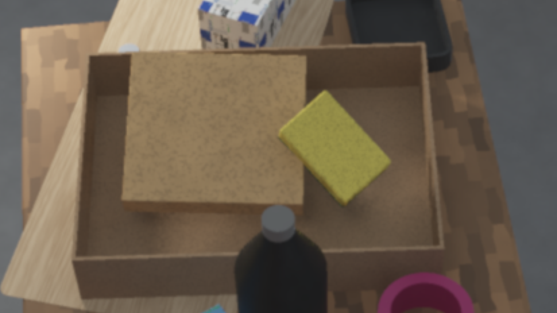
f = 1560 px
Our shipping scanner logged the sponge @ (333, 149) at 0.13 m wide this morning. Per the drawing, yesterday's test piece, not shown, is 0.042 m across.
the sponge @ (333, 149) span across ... 0.13 m.
